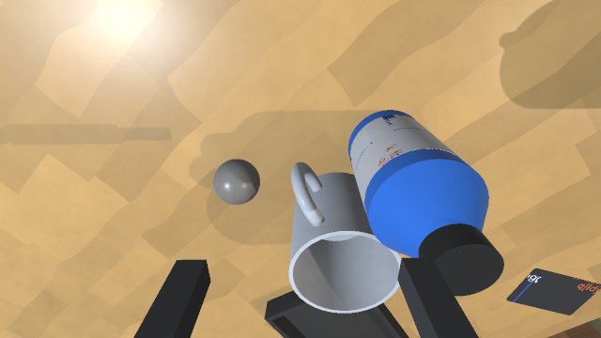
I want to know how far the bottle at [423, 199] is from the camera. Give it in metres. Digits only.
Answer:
0.131
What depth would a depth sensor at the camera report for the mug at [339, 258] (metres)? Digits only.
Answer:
0.263
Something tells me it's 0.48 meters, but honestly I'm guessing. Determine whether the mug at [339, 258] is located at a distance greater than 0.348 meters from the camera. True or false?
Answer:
False.
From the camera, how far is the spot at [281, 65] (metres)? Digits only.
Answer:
0.214
